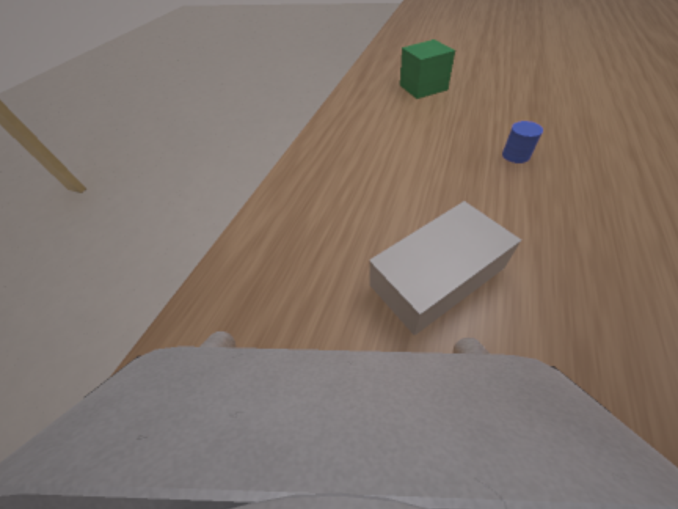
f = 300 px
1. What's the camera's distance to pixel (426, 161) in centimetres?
approximately 30.3 cm
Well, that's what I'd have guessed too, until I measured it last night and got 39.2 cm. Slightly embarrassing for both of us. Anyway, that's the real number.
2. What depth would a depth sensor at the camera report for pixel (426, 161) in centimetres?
39.2 cm
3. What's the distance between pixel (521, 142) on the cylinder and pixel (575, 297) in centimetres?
approximately 19.3 cm
